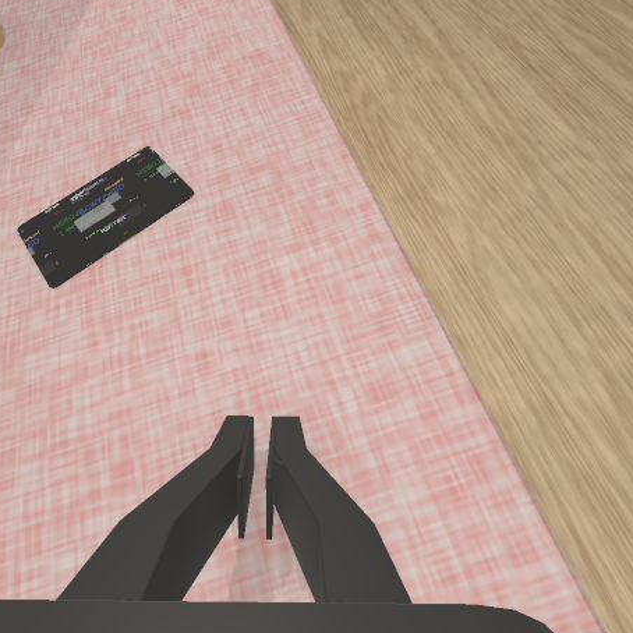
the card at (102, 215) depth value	0.234m
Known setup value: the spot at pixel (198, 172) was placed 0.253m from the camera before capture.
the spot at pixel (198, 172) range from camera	0.253m
